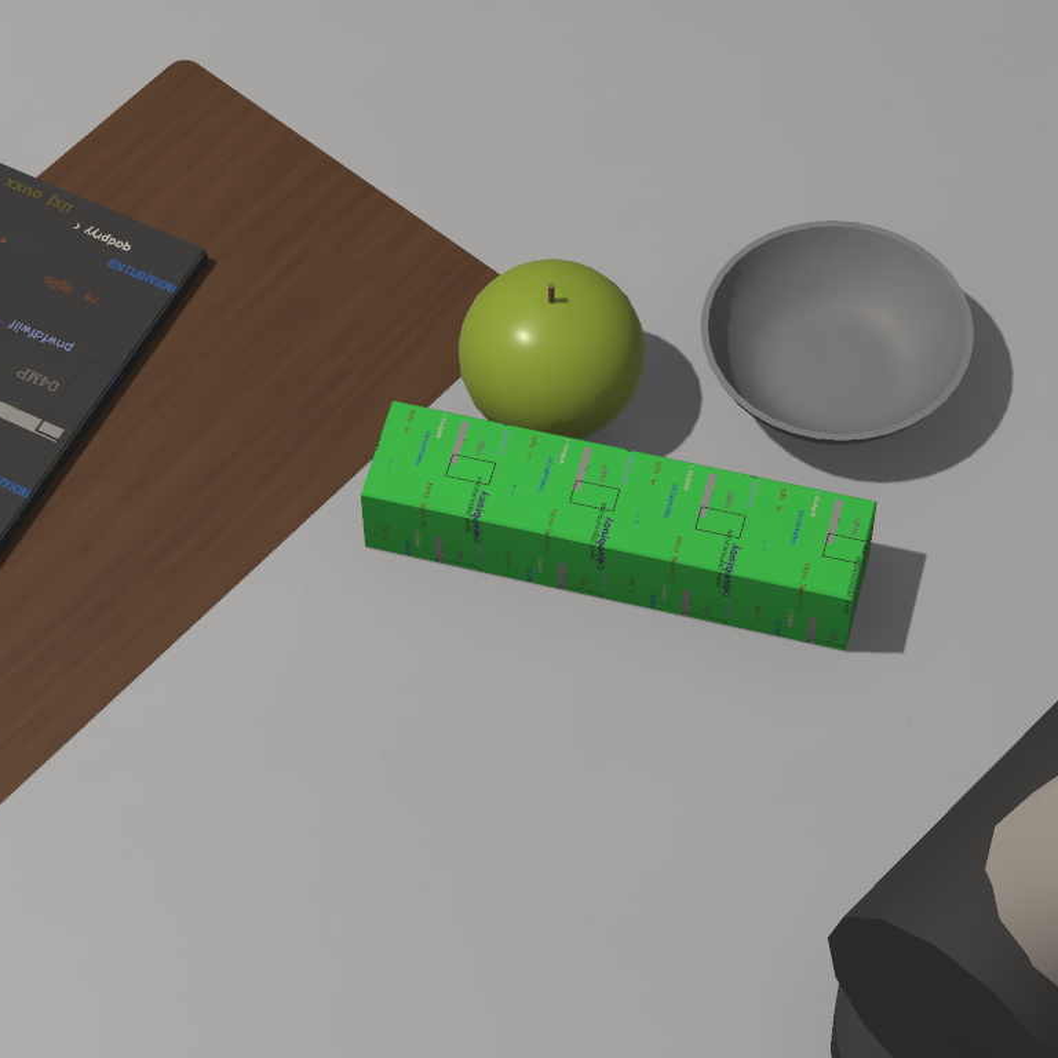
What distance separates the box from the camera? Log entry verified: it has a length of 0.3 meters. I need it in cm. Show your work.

Physical span: about 30.0 cm (your figure)
Edges: (370, 471), (863, 576)
Apparent span = sqrt((863 - 370)^2 + (576 - 471)^2) = 504 px
Focal length: about 3450 px
Distance = focal length * physical span / apparent span = 3450 * 30.0 / 504 = 205.4 cm
